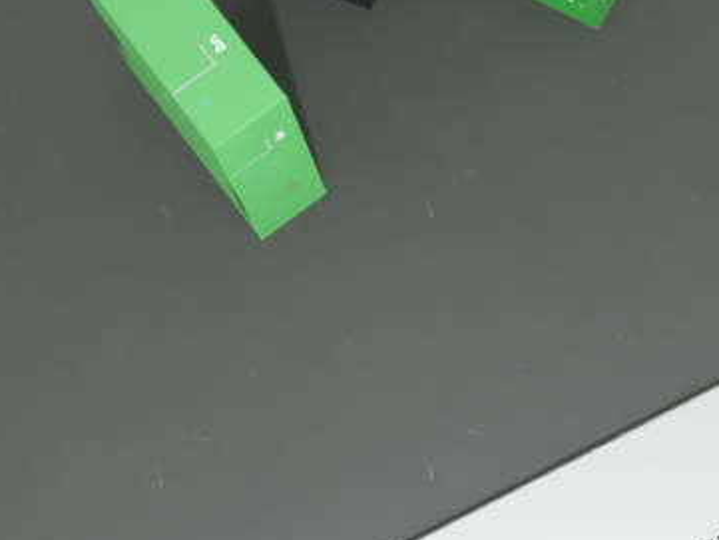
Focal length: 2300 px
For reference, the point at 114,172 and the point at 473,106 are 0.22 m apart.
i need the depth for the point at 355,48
1.4 m
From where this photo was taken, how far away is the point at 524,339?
1.33 m
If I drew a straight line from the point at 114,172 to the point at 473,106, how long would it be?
0.22 m
